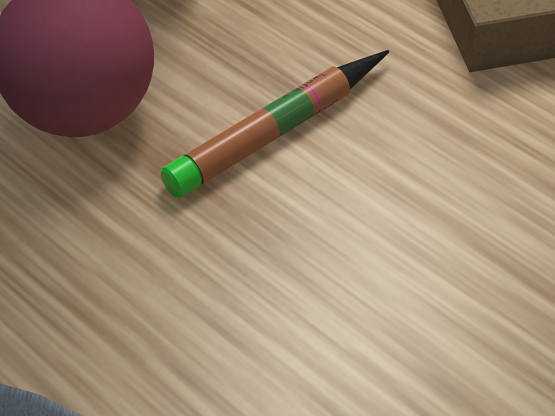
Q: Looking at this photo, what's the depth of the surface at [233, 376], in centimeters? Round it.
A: approximately 37 cm
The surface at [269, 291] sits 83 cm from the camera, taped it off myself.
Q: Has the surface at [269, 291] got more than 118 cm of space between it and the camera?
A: no
